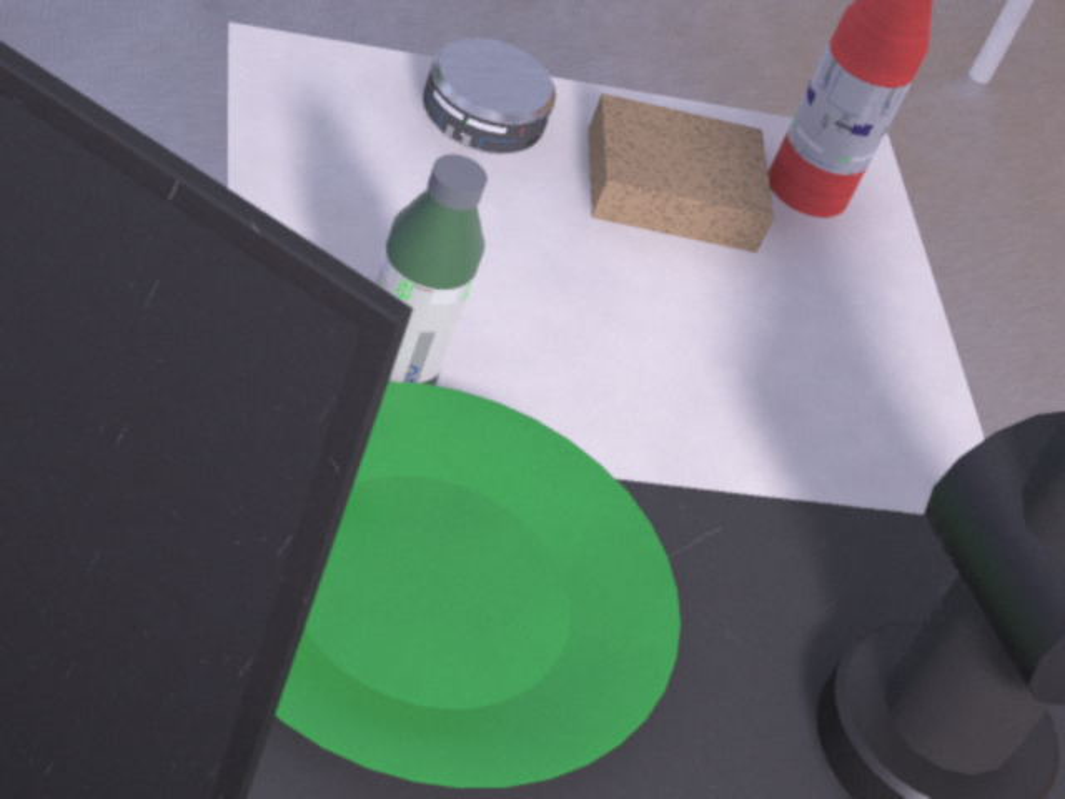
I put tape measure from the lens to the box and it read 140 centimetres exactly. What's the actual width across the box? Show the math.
Depth ≈ 140.0 cm (your figure)
Edge pixels: (589, 153), (770, 192)
Size in pixels = √((770 − 589)² + (192 − 153)²) = 185 px
Focal length ≈ 2120 px
True size = depth × size in pixels ÷ focal length = 140.0 × 185 ÷ 2120 = 12.2 cm
